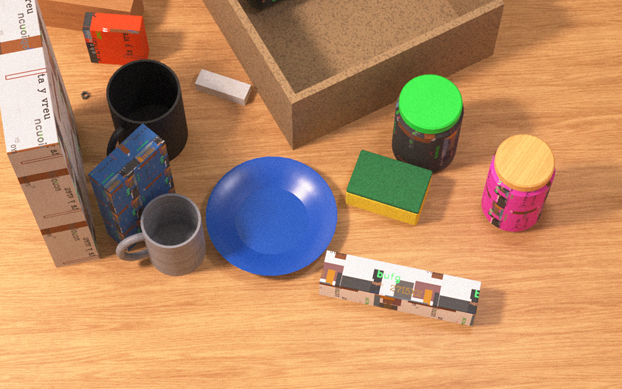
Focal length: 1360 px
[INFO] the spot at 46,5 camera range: 1.77 metres.
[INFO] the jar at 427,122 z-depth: 1.62 metres.
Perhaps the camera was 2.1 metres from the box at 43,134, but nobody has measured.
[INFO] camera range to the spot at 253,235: 1.68 metres.
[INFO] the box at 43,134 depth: 1.41 metres.
